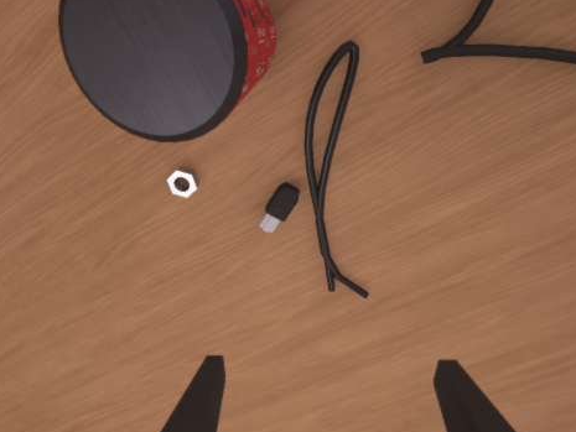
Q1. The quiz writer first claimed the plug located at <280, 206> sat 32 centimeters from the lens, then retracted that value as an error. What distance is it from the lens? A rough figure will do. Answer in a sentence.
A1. The z-distance from the camera to the plug located at <280, 206> is 27 centimeters.

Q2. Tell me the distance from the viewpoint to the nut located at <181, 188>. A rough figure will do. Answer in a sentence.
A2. The distance between the lens and the nut located at <181, 188> is 28 centimeters.

